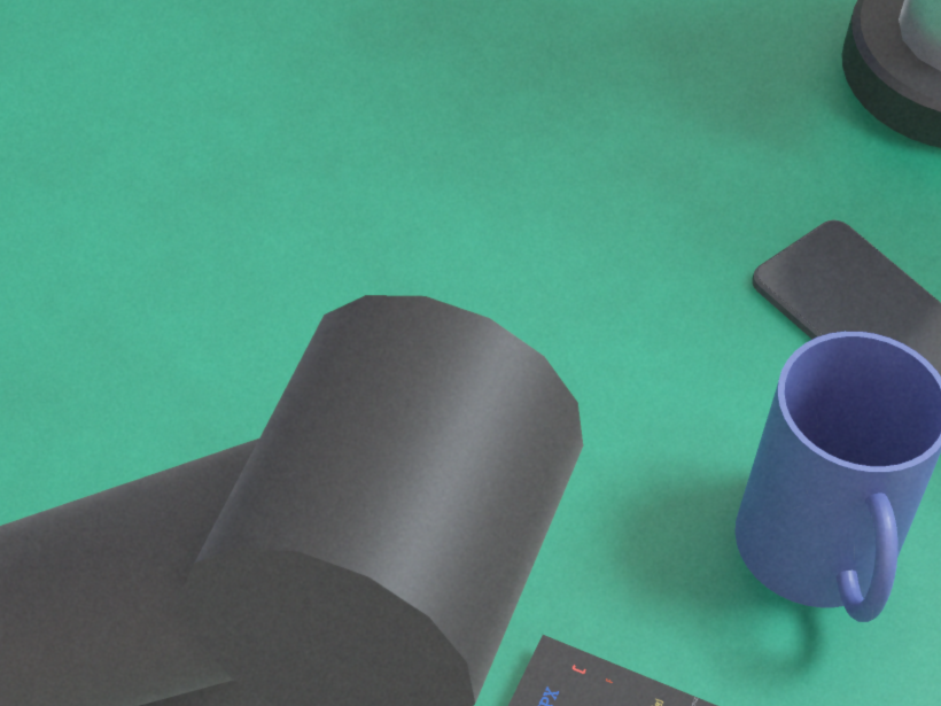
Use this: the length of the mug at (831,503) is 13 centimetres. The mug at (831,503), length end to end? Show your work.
True size = 13.0 cm (your figure)
Answer: 13.0 cm
